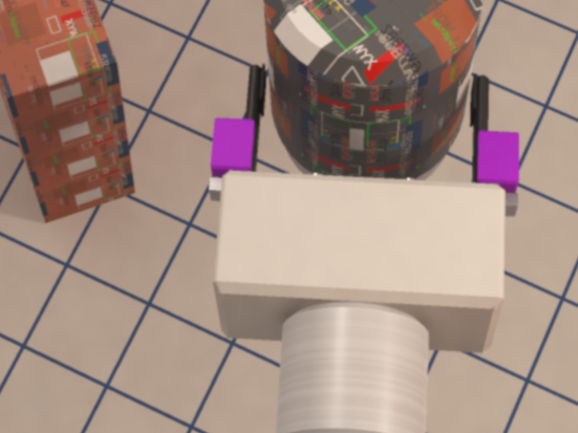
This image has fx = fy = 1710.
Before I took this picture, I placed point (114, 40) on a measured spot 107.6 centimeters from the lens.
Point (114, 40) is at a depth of 107.6 centimeters.
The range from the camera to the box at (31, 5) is 85.9 centimeters.
